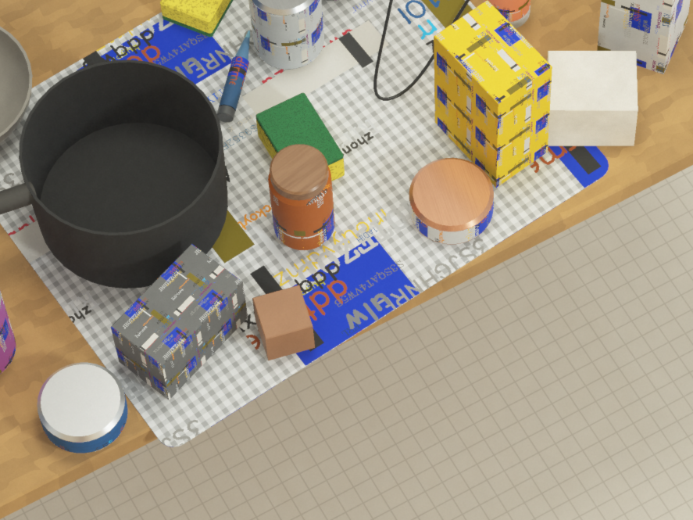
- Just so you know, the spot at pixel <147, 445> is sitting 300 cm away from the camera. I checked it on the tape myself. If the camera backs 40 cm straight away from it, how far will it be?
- 340 cm
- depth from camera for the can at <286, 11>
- 250 cm
